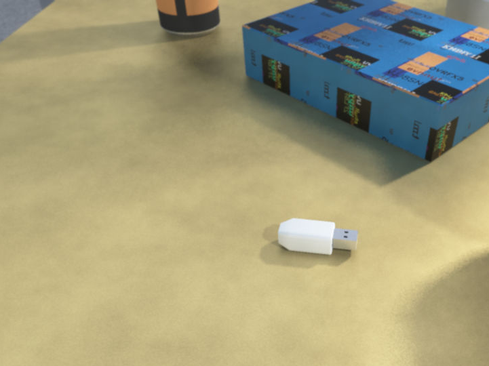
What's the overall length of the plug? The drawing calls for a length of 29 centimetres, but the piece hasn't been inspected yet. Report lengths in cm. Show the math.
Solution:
Distance ≈ 26.1 cm
Endpoints: (278, 232), (356, 241)
Apparent size = √((356 − 278)² + (241 − 232)²) = 79 px
Focal length ≈ 530 px
Real size = distance × apparent size / focal length = 26.1 × 79 / 530 = 3.9 cm
